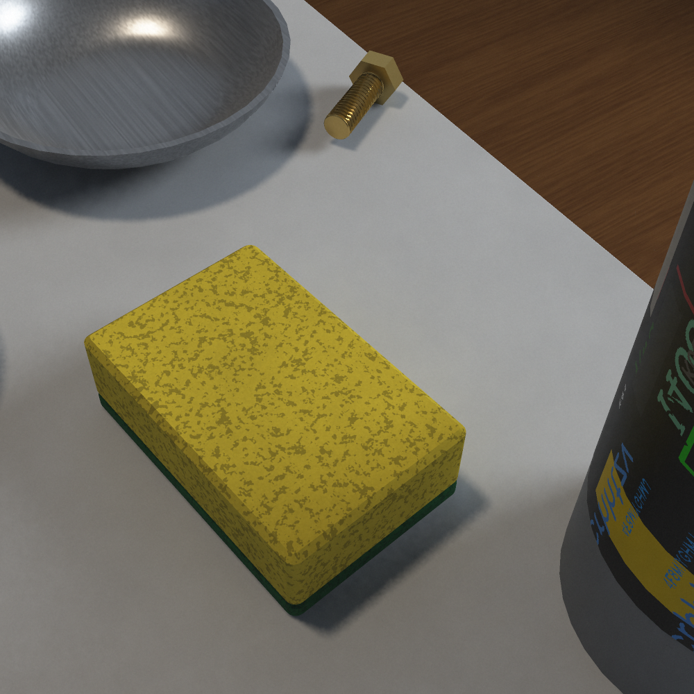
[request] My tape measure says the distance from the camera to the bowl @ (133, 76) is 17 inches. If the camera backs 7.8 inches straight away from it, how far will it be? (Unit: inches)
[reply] That would be 24.8 inches.
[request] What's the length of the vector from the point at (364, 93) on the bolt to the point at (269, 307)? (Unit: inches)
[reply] Straight line: 5.5 inches.
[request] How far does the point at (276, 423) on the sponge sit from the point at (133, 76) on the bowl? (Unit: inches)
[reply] It comes to 8.5 inches.
